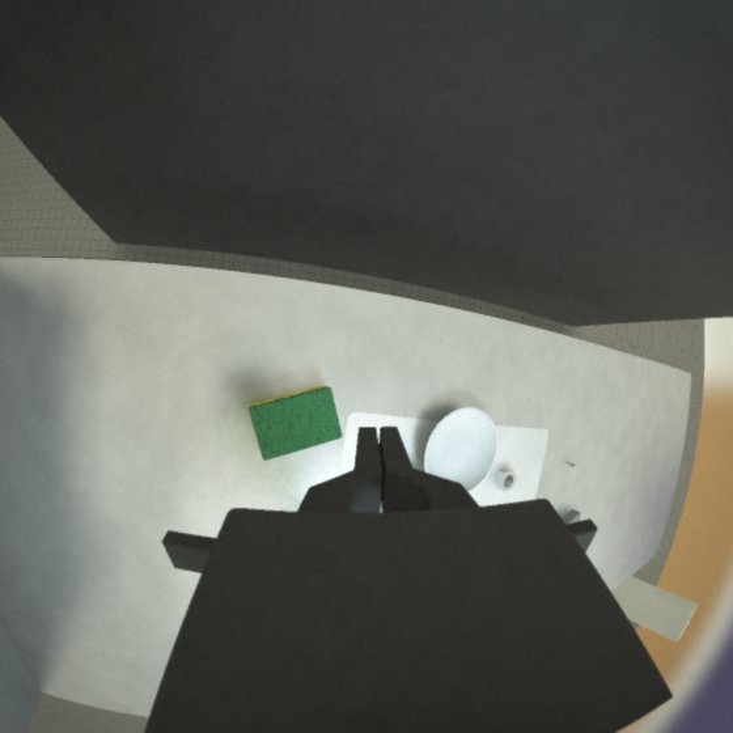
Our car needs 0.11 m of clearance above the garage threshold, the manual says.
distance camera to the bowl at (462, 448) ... 0.46 m
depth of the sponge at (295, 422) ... 0.35 m
